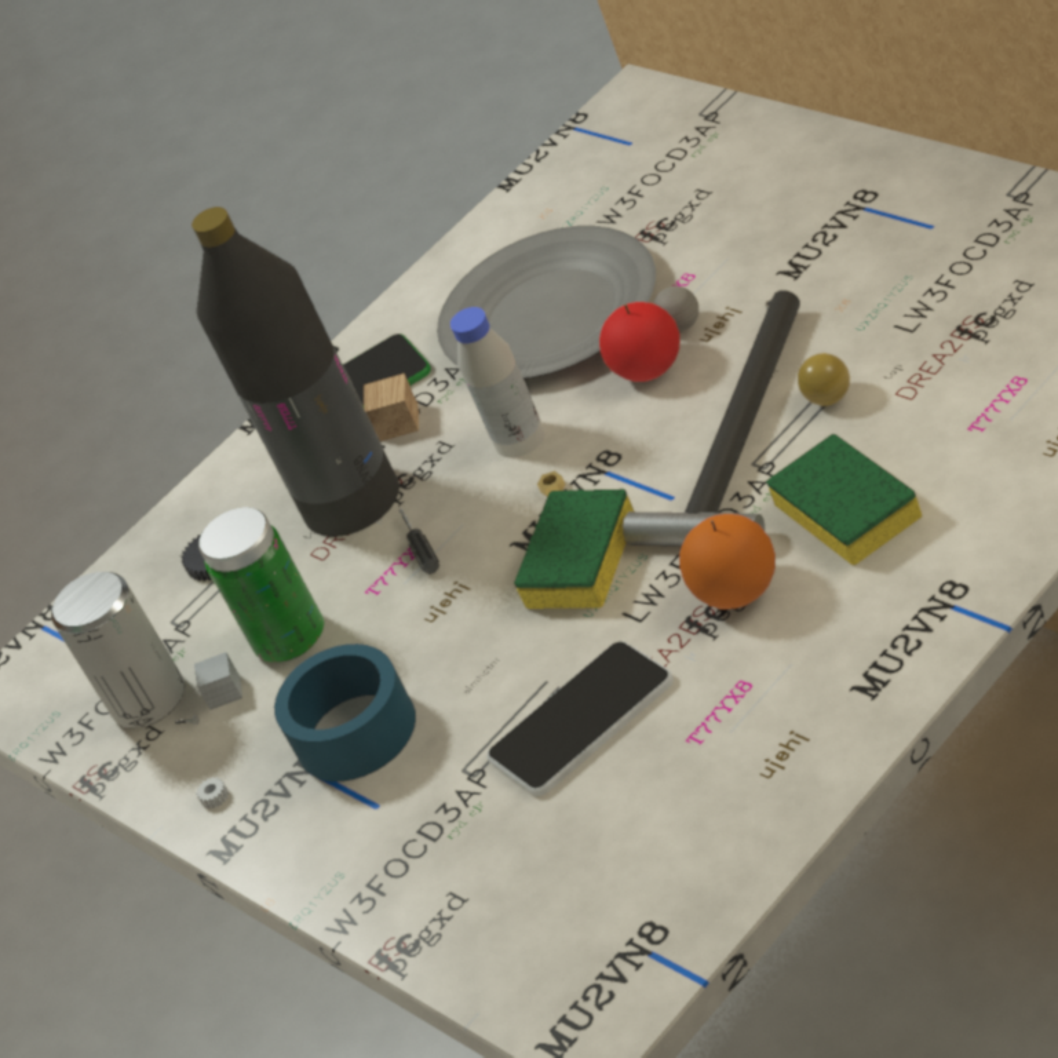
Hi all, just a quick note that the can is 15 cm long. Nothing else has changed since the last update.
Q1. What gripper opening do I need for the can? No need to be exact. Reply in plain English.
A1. 7 cm wide.

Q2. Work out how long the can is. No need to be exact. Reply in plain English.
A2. It's 15 cm long.

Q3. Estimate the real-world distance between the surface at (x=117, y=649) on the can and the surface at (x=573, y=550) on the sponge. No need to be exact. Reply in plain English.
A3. Straight line: 41 cm.

